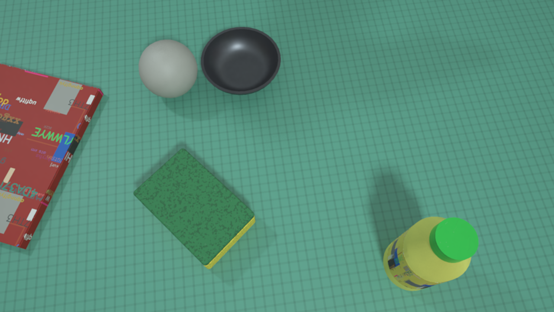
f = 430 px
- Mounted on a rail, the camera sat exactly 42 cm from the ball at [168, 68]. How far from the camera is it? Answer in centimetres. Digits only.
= 42
